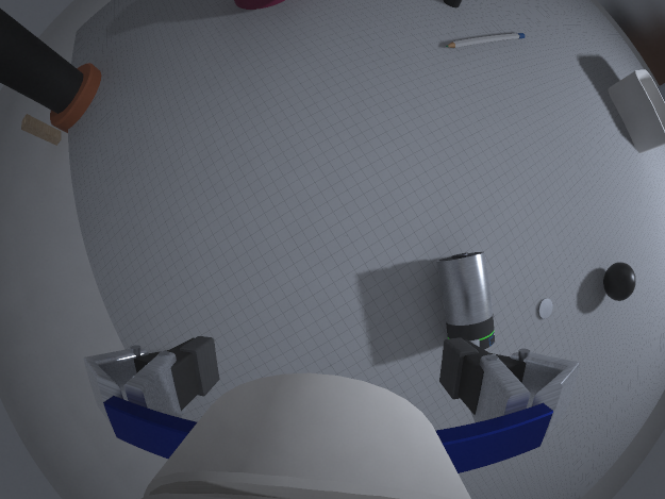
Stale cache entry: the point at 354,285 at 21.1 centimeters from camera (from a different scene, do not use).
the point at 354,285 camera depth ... 17.5 centimeters
